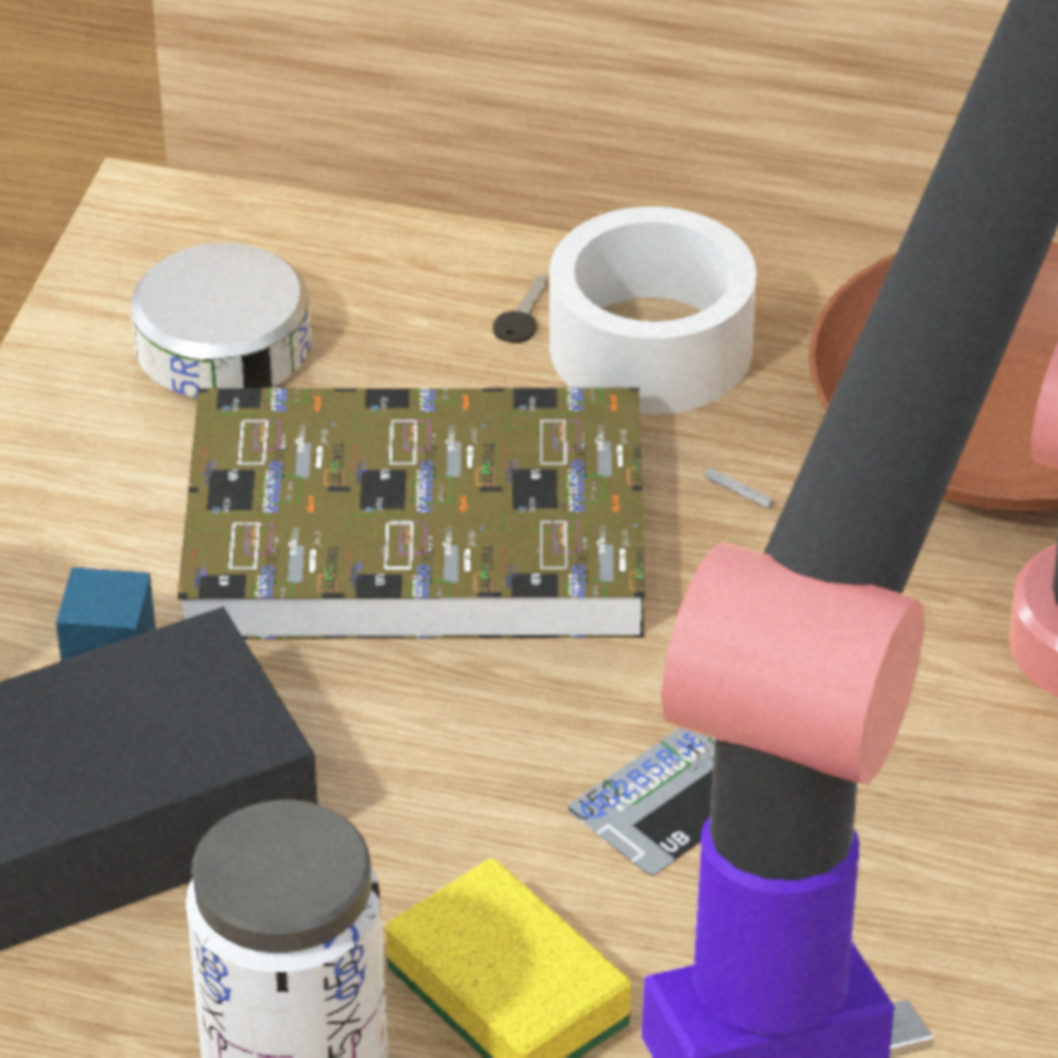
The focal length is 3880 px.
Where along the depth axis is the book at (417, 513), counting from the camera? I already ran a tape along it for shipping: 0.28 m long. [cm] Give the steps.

True size ≈ 28.0 cm (given)
Edge pixels: (186, 513), (642, 513)
Size in pixels = 642 - 186 = 456 px
Distance = focal length * true size / size in pixels = 3880 * 28.0 / 456 = 238.2 cm
